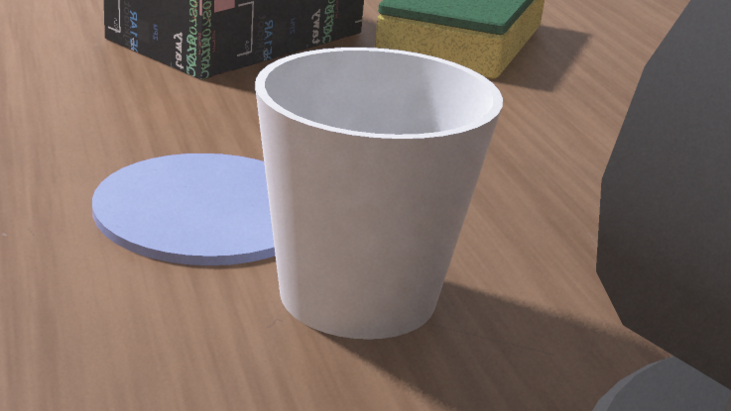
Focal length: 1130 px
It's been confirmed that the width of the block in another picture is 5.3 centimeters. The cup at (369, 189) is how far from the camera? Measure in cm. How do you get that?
True size ≈ 6.6 cm
Endpoints: (269, 203), (477, 178)
Size in the image = sqrt((477 - 269)^2 + (203 - 178)^2) = 209 px
Depth = focal length * true size / size in the image = 1130 * 6.6 / 209 = 35.7 cm
